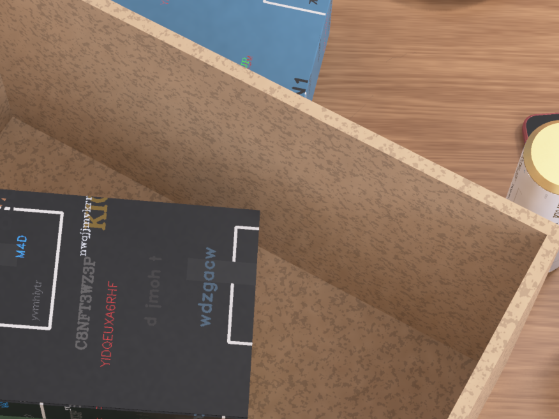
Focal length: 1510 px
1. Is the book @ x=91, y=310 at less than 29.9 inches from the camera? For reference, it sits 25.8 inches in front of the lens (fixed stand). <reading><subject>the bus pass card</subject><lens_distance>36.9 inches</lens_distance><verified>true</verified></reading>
Yes.
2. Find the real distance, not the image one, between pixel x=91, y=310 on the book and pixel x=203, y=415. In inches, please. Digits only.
2.6
